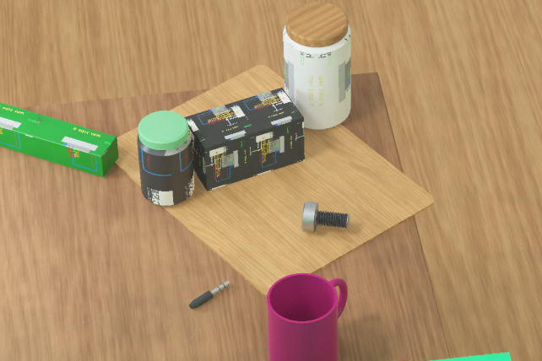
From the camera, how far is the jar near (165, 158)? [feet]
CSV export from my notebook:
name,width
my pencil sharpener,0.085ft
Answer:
9.1ft
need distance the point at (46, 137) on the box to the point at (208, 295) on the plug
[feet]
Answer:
1.1ft
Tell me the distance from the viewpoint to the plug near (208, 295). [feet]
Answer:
8.9ft
